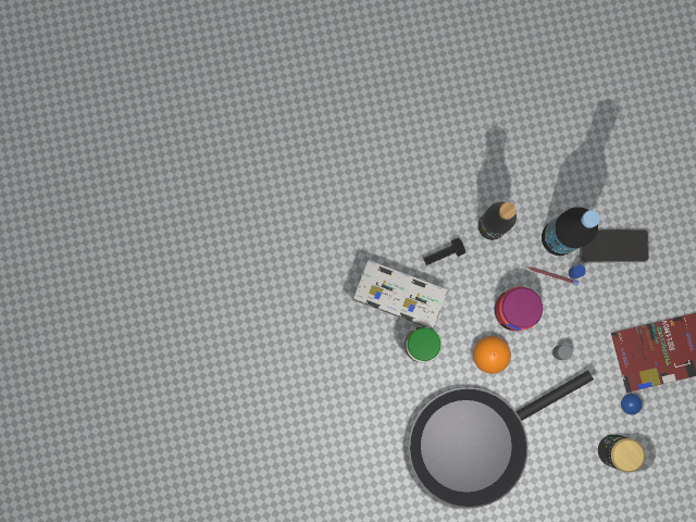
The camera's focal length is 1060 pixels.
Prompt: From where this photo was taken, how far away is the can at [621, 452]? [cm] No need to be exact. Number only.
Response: 205

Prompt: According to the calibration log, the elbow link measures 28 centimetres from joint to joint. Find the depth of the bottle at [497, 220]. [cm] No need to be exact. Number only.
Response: 204

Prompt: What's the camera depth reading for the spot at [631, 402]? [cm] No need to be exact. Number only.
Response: 214

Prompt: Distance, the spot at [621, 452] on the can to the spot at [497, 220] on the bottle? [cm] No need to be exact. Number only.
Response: 51

